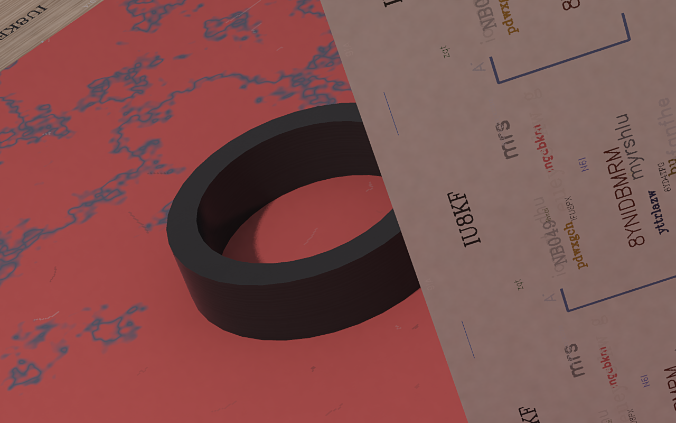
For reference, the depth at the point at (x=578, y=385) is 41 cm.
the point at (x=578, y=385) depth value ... 41 cm
